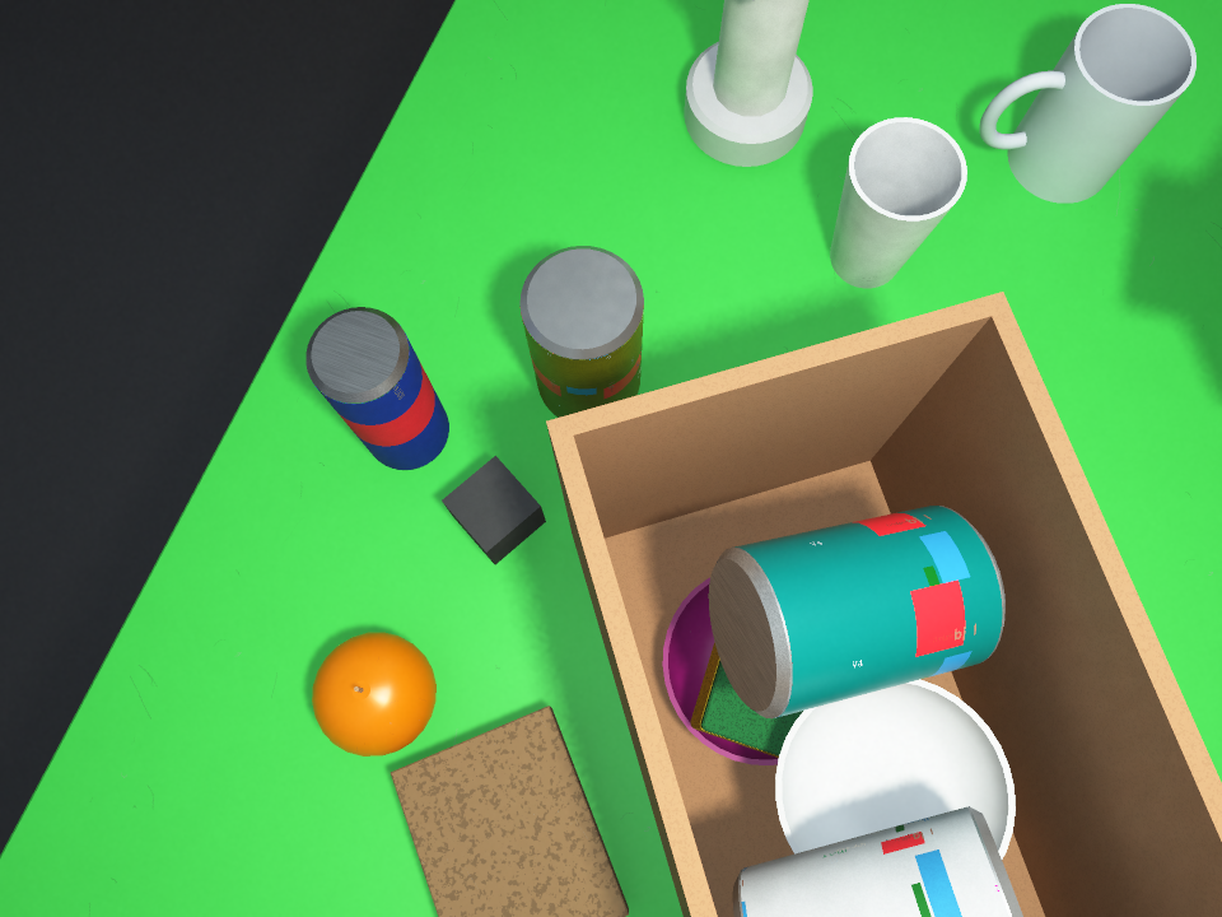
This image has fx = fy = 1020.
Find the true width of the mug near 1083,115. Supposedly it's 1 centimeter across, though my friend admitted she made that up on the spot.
approx. 7 centimeters
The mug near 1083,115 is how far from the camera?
approx. 60.6 centimeters
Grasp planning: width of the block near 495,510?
approx. 4.2 centimeters
